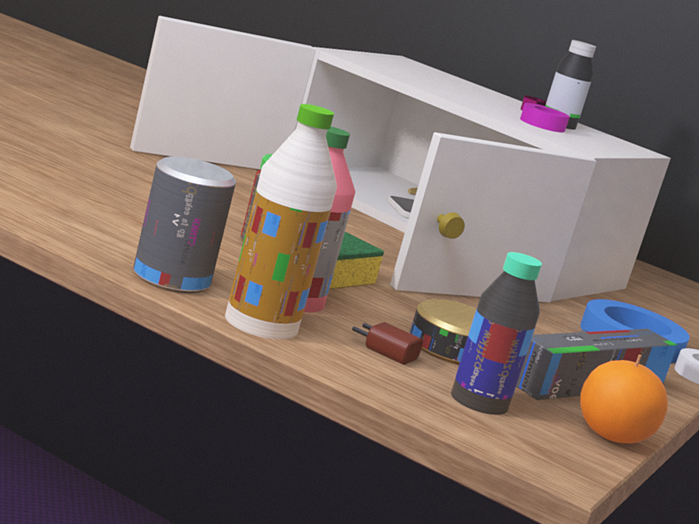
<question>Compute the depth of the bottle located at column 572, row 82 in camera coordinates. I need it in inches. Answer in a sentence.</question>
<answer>Along the camera's viewing axis, the bottle located at column 572, row 82 is 61 inches out.</answer>
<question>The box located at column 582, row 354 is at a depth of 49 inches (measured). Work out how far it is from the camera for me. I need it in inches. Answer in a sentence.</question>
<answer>The camera is separated from the box located at column 582, row 354 by 49 inches.</answer>
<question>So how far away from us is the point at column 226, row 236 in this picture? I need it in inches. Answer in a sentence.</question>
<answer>The camera is separated from the point at column 226, row 236 by 57.8 inches.</answer>
